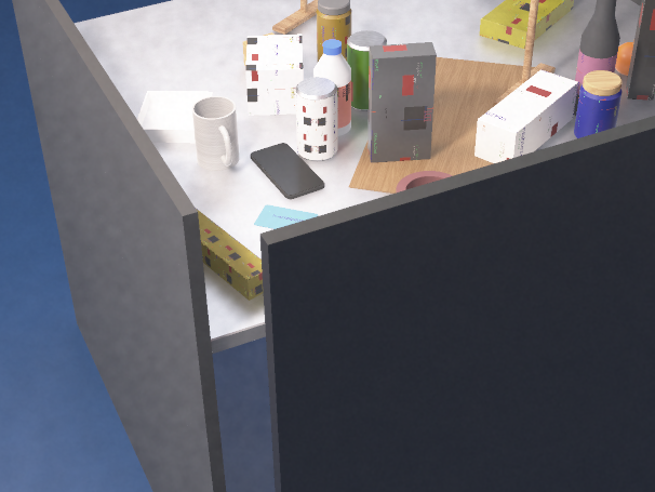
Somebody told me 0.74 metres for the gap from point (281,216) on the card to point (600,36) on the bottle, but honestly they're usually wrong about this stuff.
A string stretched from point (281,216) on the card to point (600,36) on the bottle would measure 0.59 metres.
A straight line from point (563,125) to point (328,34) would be 0.43 metres long.
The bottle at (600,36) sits 1.83 metres from the camera.
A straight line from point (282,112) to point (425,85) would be 0.3 metres long.
